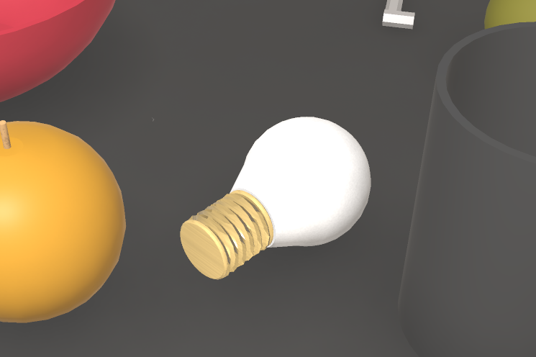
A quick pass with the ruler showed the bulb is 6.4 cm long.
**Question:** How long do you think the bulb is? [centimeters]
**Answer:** 6.4

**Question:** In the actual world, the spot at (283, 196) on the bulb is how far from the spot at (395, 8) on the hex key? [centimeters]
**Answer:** 17.4

